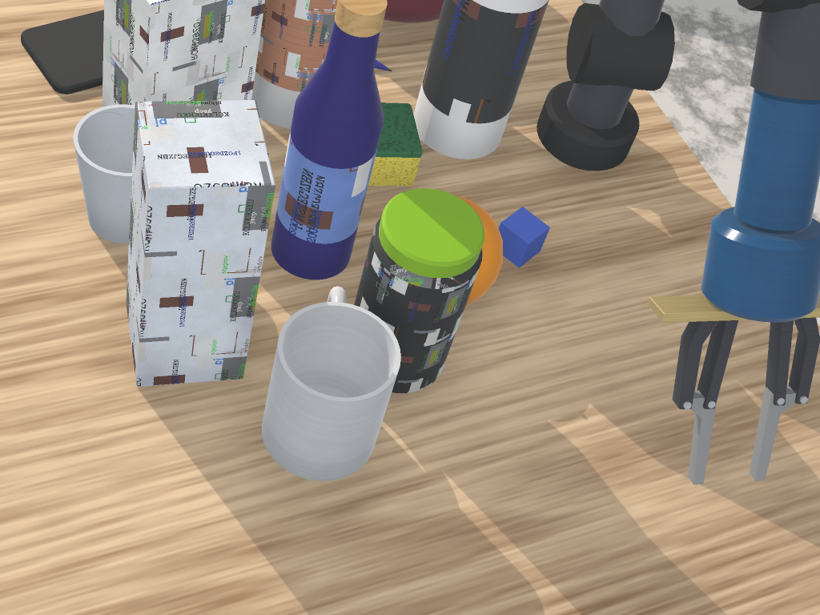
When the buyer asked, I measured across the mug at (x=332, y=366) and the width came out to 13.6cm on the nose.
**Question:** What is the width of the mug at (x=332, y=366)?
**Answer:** 13.6cm

